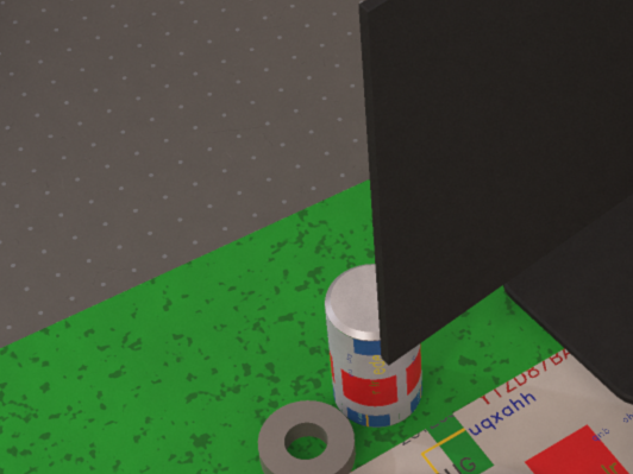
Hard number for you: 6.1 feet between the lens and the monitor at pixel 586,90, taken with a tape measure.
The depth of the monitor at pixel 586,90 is 6.1 feet.
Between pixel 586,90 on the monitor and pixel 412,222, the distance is 0.7 feet.
